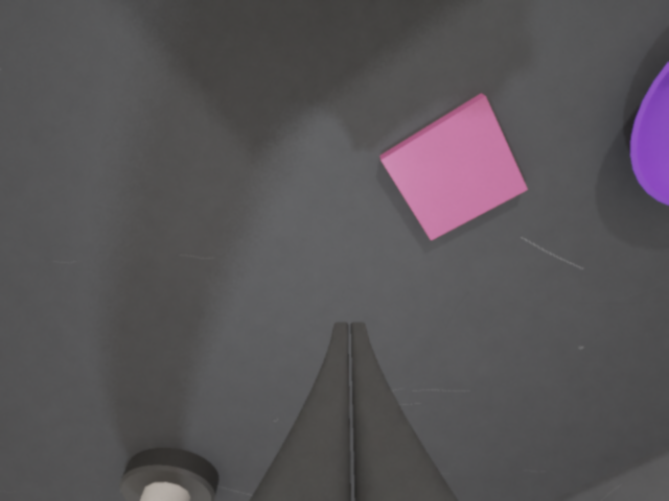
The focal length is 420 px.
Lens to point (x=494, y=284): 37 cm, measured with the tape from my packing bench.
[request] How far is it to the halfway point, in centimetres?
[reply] 18.5 cm.
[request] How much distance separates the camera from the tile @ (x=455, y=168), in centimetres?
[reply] 30.3 cm.
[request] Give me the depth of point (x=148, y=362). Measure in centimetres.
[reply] 42.3 cm.
